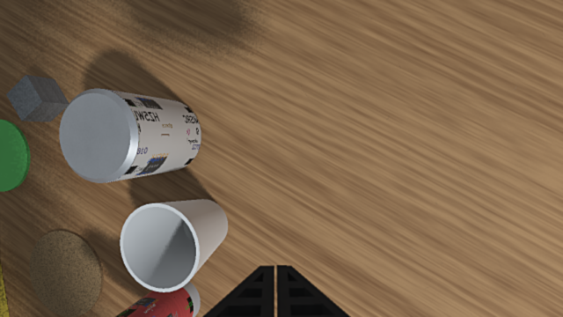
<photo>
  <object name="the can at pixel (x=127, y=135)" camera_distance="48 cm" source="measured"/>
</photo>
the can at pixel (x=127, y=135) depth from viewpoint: 48 cm
